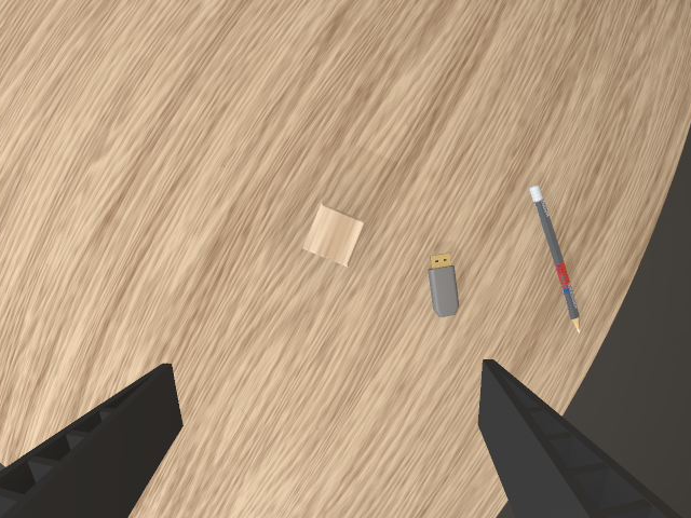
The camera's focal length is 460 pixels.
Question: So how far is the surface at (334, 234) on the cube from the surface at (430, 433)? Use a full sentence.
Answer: As the crow flies, the surface at (334, 234) on the cube to the surface at (430, 433) is 17 cm.

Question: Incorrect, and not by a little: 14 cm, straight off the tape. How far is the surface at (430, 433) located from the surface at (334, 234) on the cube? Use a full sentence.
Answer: Between the surface at (334, 234) on the cube and the surface at (430, 433), the distance is 14 cm.

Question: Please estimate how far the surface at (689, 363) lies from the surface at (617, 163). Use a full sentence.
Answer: From the surface at (689, 363) to the surface at (617, 163) it is 132 cm.

